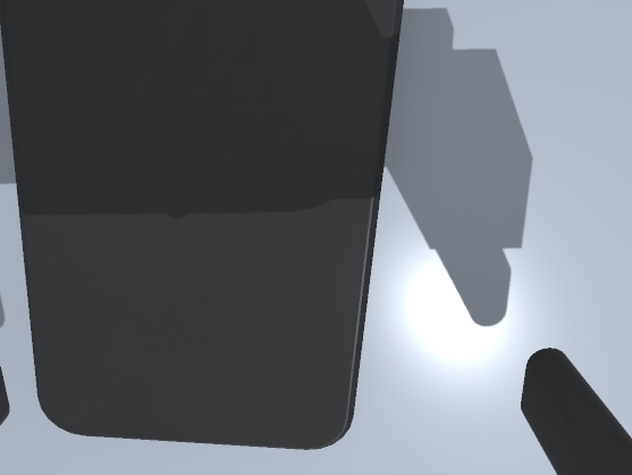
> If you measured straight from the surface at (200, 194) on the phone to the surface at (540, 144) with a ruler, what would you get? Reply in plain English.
Somewhere around 7.1 centimetres.
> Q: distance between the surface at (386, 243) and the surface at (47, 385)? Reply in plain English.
Around 8.3 centimetres.
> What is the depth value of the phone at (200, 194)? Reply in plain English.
Roughly 11.5 centimetres from the viewpoint.
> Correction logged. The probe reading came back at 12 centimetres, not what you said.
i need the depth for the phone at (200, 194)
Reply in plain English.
That's 12 centimetres.
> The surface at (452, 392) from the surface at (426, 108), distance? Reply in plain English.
It comes to 7.2 centimetres.
